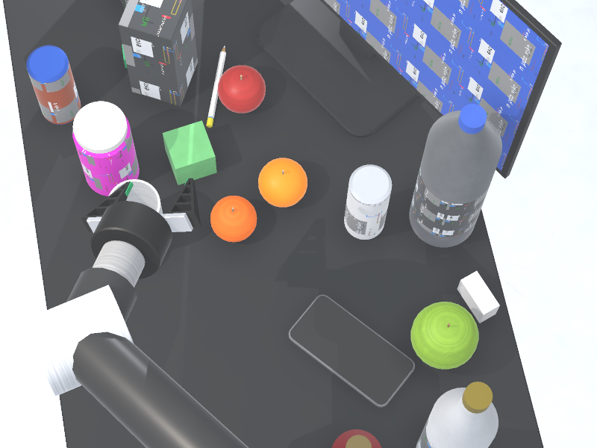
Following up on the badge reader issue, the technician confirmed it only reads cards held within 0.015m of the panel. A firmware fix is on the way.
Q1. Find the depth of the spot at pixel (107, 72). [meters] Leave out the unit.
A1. 1.96

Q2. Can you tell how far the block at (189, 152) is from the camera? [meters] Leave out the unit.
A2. 1.86

